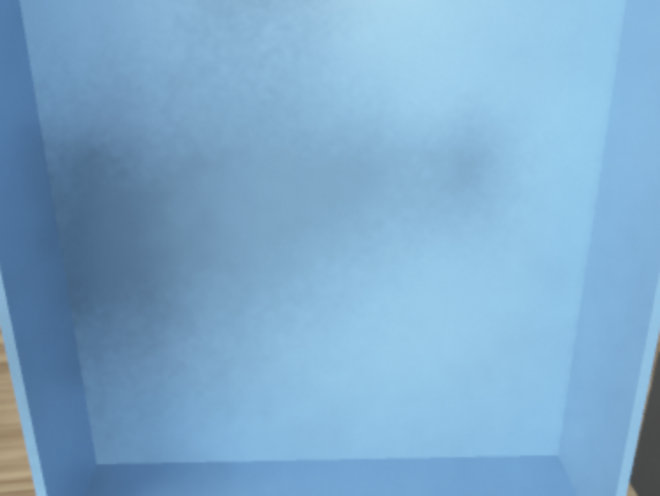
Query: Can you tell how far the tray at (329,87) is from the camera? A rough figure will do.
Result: It's roughly 20 centimeters from the lens.
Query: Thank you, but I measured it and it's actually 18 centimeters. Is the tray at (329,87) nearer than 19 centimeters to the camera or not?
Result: yep
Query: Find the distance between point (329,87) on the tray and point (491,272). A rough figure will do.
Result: Straight line: 8 centimeters.
